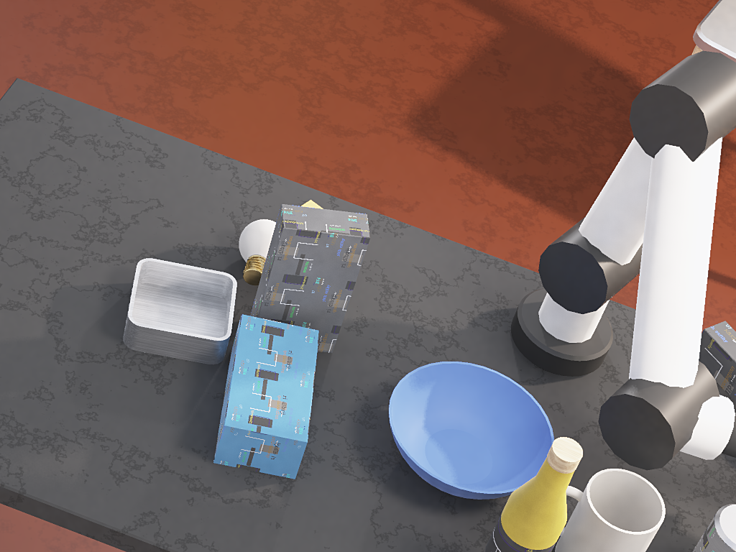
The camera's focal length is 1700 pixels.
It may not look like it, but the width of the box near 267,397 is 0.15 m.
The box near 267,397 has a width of 0.15 m.
